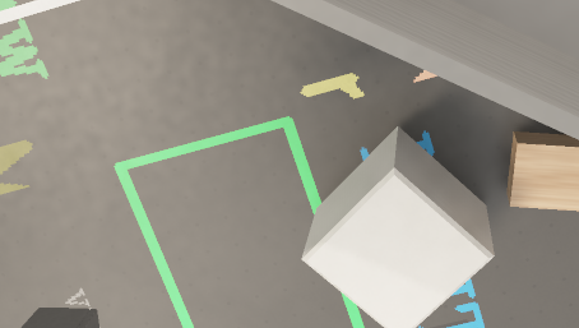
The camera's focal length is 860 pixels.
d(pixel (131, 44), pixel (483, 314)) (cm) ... 12.6
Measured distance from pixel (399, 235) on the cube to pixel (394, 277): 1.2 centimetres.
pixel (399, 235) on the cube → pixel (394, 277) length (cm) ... 1.2
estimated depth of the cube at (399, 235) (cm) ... 21.5
